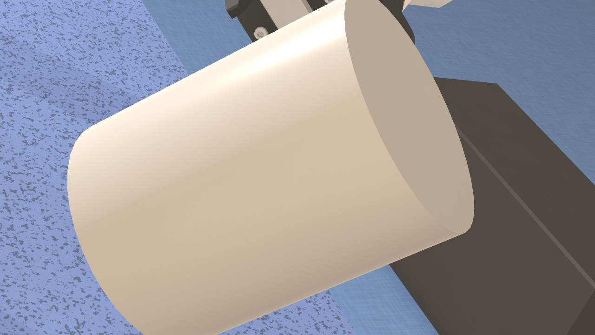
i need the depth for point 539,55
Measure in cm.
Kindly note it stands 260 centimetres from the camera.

260 centimetres

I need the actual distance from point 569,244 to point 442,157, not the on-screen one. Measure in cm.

115.8 centimetres

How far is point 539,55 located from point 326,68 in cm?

240.7 centimetres

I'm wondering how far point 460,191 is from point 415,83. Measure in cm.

2.9 centimetres

